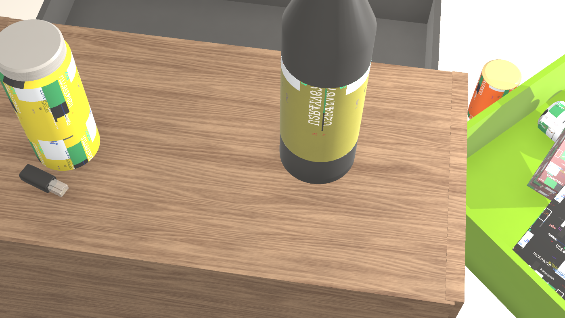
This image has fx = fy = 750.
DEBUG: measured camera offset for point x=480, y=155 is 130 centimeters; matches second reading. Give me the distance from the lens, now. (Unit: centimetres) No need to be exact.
It's 130 centimeters, as stated.
